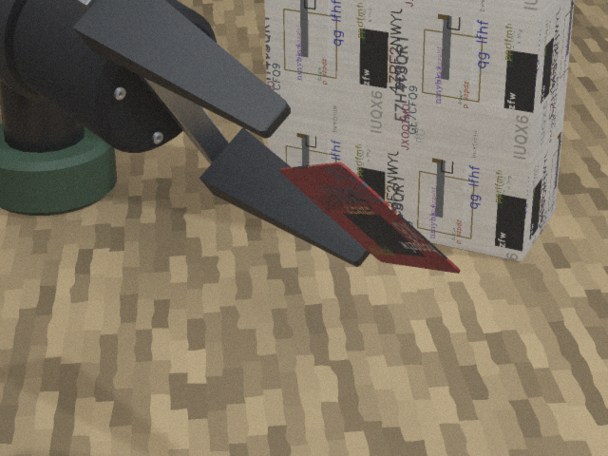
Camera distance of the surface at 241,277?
Roughly 70.8 centimetres.

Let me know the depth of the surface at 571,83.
It's 95 centimetres away.

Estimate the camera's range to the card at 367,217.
Its depth is about 45.3 centimetres.

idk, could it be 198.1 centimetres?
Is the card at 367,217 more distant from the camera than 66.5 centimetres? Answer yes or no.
No

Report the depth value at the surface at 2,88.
It's 76 centimetres away.

